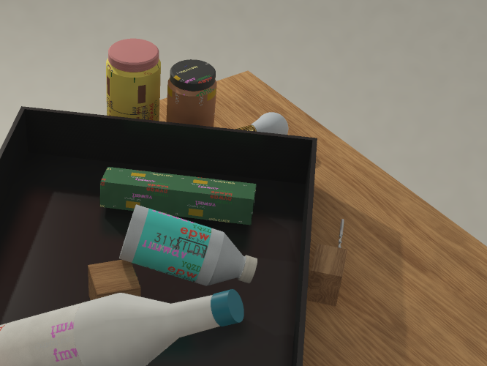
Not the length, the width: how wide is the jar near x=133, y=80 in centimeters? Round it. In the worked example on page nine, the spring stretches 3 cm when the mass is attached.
7 cm.
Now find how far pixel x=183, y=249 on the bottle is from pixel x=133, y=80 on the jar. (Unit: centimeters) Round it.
34 cm.
